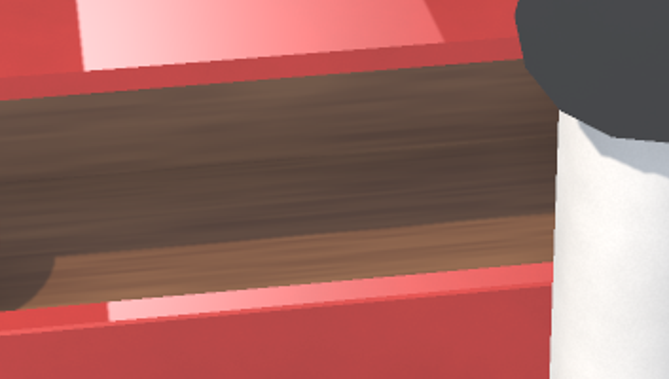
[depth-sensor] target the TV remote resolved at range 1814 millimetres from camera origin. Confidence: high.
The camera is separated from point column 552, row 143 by 1112 millimetres.
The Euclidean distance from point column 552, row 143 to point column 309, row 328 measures 293 millimetres.
